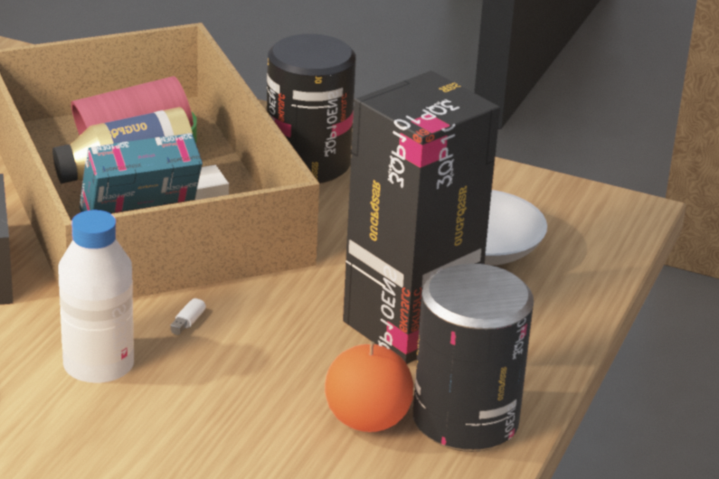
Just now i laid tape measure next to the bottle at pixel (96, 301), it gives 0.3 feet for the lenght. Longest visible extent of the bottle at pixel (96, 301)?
0.3 feet
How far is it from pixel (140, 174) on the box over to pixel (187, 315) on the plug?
0.3 feet
